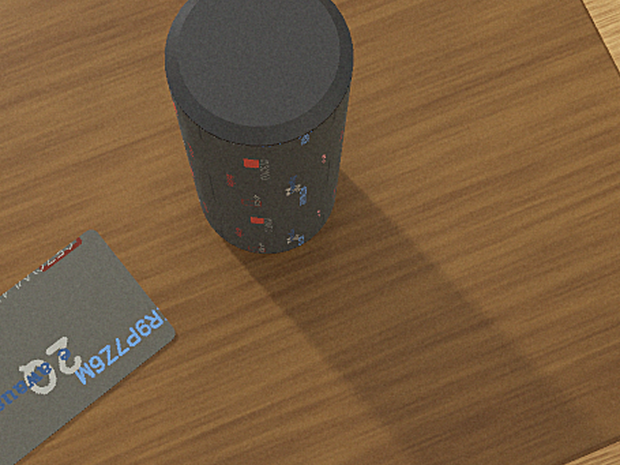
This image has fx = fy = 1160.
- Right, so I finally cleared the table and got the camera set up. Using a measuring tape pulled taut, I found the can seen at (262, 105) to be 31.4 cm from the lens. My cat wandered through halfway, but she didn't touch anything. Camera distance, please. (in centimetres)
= 31.4
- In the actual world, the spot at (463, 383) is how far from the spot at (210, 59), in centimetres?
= 17.5
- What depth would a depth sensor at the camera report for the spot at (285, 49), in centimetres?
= 31.8
